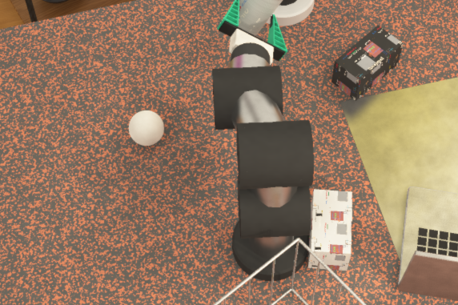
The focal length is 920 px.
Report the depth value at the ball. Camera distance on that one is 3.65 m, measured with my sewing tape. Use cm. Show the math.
Distance = 365.0 cm, as given
No estimate is needed, so the answer is 365.0 cm.
